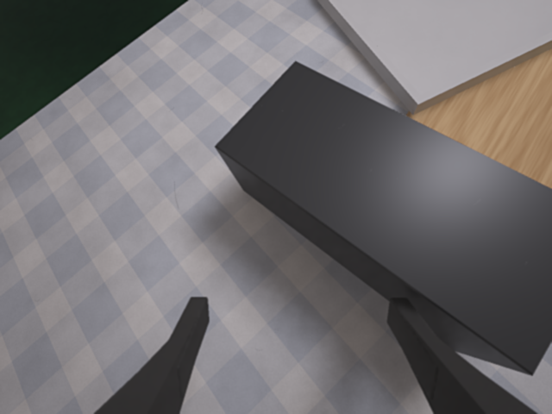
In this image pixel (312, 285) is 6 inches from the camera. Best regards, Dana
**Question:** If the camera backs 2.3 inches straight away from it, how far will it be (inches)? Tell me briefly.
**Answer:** That comes to 8.3 inches.

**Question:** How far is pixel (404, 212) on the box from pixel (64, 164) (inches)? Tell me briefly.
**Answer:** 9.3 inches

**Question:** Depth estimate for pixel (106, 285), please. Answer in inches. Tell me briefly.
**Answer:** 6.7 inches.

